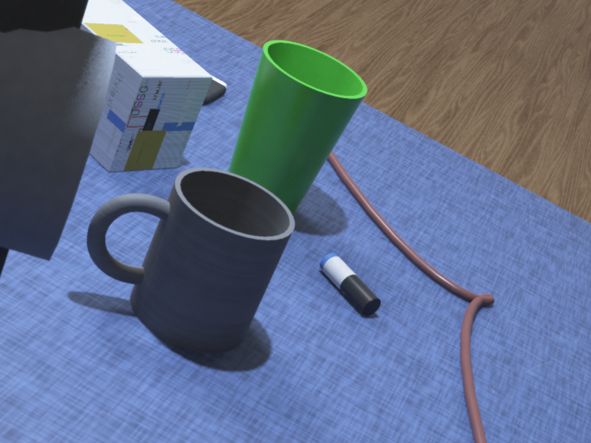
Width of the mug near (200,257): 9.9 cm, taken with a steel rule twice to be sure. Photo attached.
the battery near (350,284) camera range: 80.9 cm
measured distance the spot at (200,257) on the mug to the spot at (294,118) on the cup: 17.6 cm
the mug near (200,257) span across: 9.9 cm
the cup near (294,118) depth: 80.5 cm
